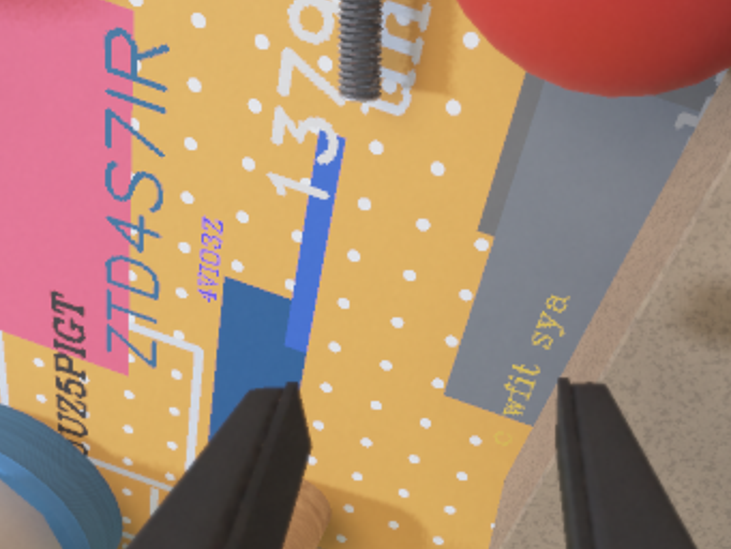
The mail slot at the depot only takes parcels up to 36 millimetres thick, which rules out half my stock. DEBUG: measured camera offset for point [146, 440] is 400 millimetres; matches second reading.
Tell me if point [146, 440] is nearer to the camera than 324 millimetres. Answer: no
